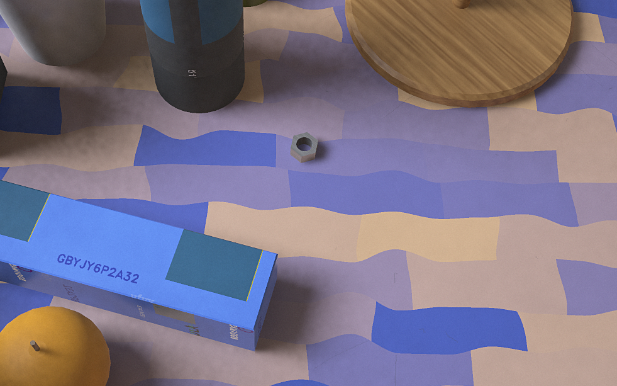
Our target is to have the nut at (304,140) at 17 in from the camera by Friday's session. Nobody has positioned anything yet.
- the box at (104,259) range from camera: 18 in.
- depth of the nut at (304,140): 21 in.
